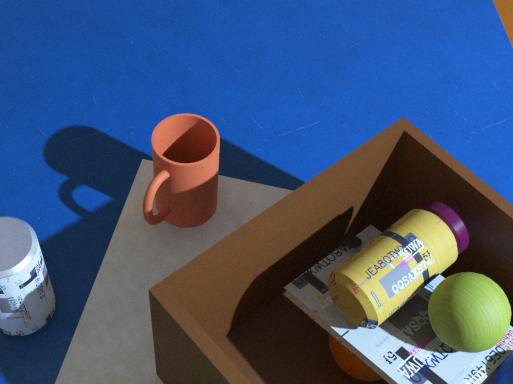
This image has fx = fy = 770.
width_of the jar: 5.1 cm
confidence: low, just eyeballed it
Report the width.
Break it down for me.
Depth ≈ 66.9 cm
Edges: (378, 236), (420, 290)
Size in pixels = √((420 - 378)² + (290 - 236)²) = 68 px
Actual size = depth · size in pixels / focal length = 66.9 · 68 / 770 = 5.9 cm
